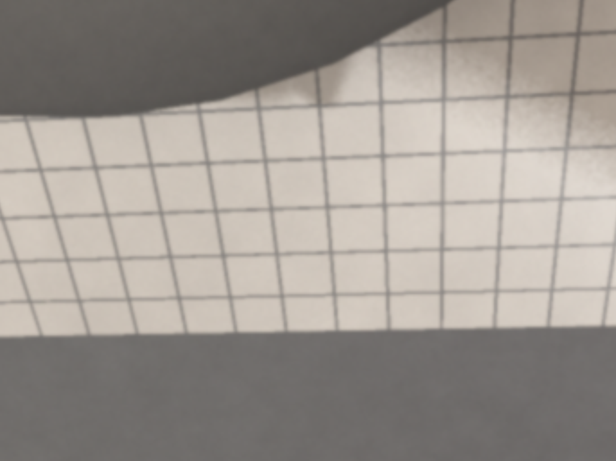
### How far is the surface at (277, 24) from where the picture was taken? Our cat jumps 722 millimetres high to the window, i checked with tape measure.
158 millimetres

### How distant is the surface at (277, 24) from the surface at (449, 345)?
998 millimetres

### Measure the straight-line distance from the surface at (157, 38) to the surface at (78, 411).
1156 millimetres

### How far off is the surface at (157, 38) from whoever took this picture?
162 millimetres

